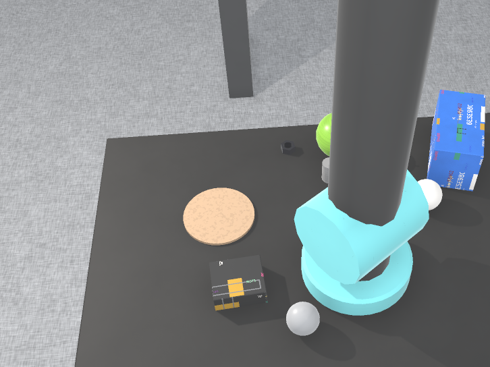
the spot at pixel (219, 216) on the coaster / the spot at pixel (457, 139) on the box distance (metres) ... 0.339
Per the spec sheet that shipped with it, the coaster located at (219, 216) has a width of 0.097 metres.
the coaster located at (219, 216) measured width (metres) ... 0.097
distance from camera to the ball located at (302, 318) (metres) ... 0.738
